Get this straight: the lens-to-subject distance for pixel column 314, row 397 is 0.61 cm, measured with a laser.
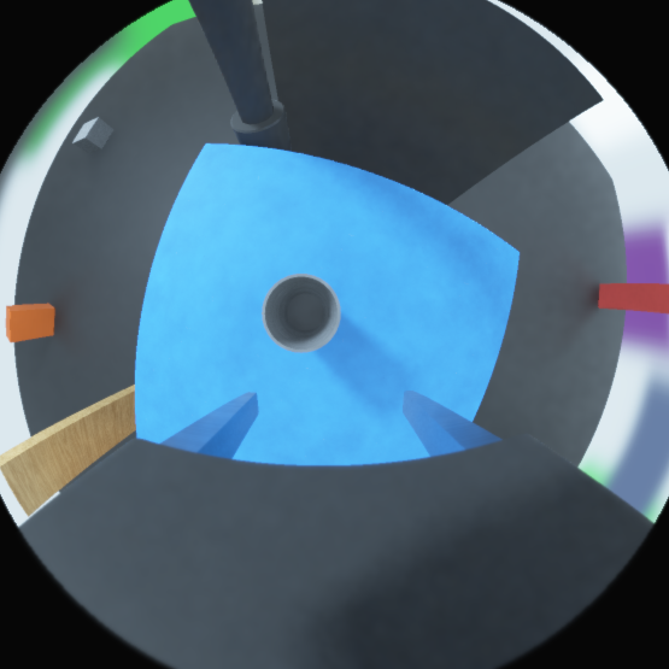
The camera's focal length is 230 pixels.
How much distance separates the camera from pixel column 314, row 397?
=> That 0.61 cm doesn't fit this picture. I'd estimate 30.3 cm.
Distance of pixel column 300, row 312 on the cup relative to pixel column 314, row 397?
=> 11.4 cm
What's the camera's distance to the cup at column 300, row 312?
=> 28.6 cm
